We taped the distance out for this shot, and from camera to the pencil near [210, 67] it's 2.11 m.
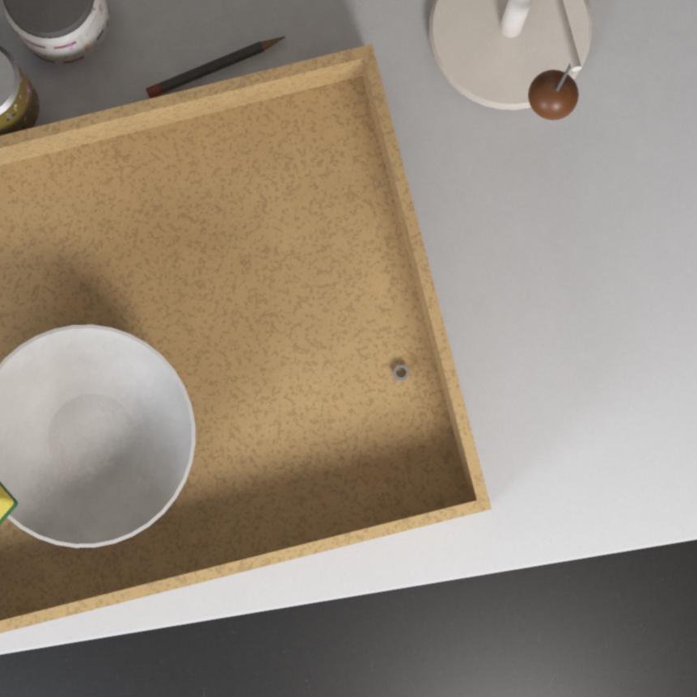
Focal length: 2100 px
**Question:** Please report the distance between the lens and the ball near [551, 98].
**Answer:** 1.9 m

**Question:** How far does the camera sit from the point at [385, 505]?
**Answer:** 2.09 m

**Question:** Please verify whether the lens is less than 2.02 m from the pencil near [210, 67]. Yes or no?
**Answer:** no

